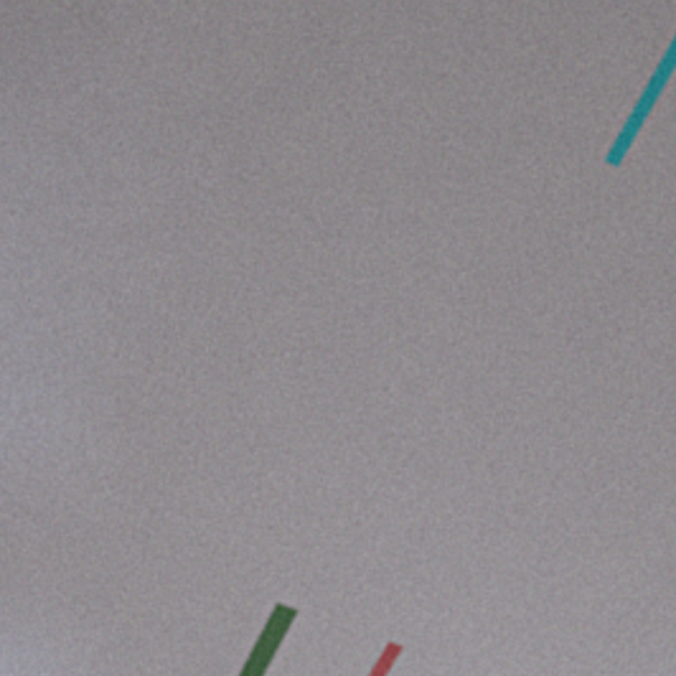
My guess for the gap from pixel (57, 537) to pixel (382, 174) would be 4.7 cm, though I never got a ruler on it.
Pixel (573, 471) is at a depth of 14.4 cm.
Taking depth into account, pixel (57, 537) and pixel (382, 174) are 6.8 cm apart.
